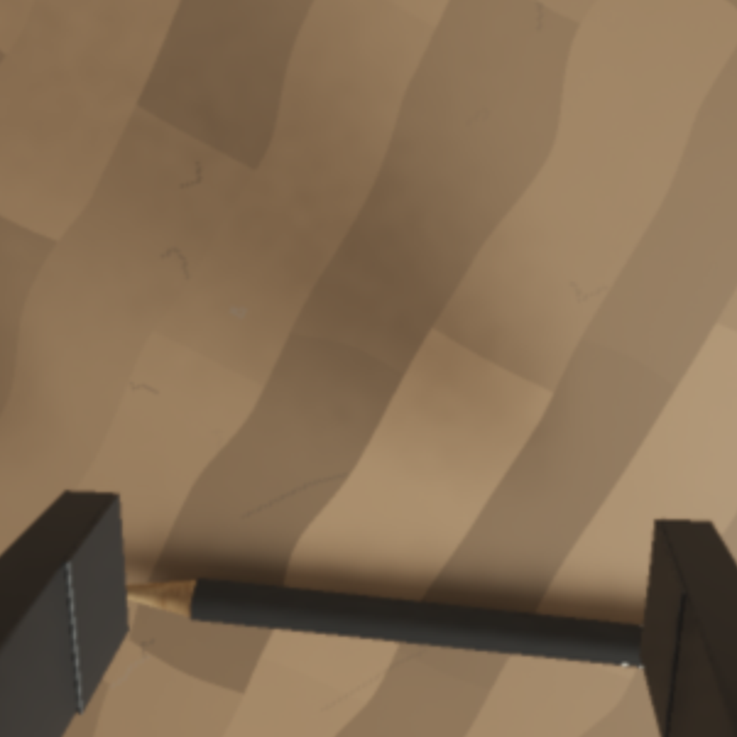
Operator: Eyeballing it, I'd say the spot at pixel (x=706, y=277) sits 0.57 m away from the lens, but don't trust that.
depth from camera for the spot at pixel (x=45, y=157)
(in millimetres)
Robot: Roughly 147 millimeters.
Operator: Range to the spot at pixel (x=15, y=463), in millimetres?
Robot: About 167 millimeters from the camera.
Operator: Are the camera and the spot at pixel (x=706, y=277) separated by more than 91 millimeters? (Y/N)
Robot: Y
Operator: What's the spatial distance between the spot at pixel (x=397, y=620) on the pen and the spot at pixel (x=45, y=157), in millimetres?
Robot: ~97 millimeters
